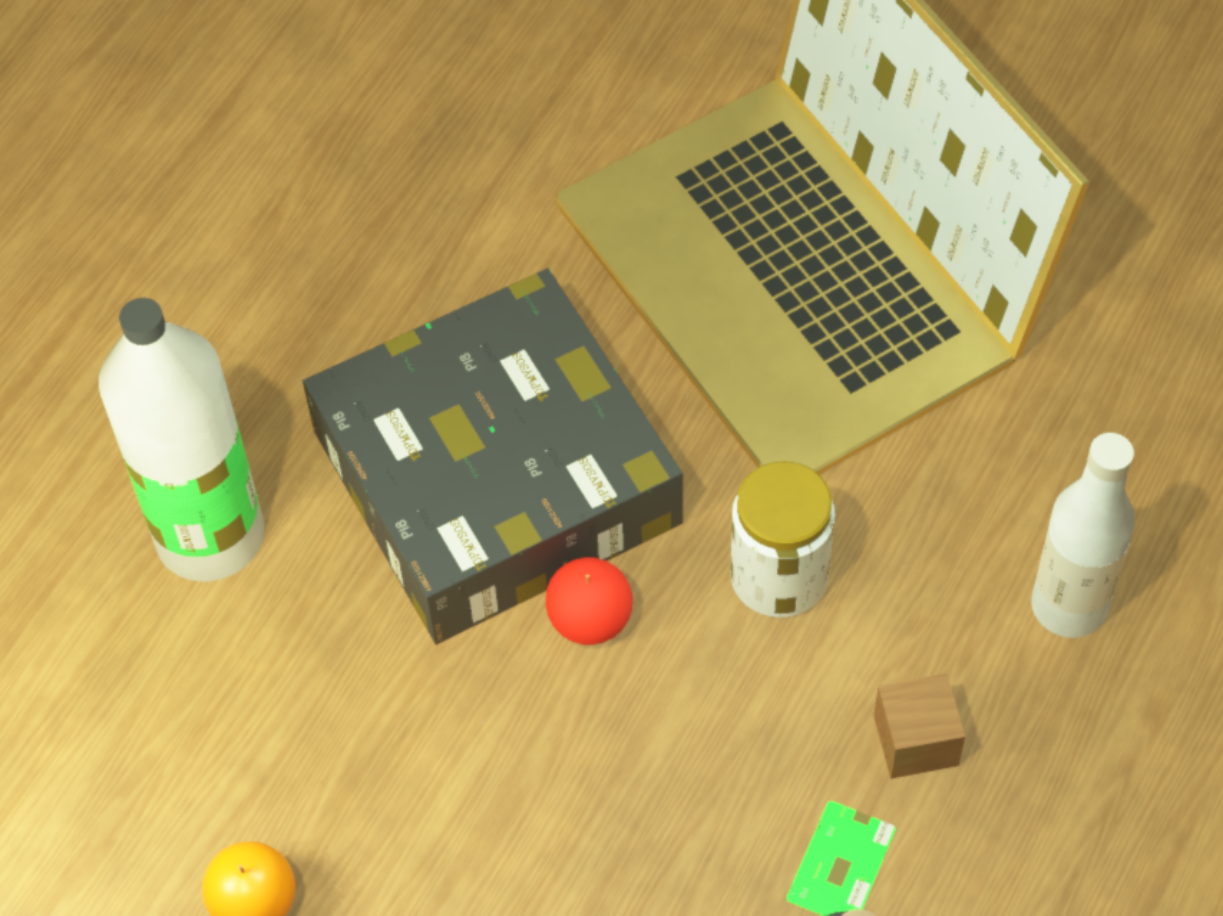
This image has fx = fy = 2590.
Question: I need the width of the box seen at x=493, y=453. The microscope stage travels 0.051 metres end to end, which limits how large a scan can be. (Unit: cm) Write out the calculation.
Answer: Distance from the camera ~ 201.6 cm
Opposite edges: (363, 515), (626, 386)
Apparent span = sqrt((626 - 363)**2 + (515 - 386)**2) = 293 px
Physical span = distance from the camera * apparent span / focal length = 201.6 * 293 / 2590 = 22.8 cm
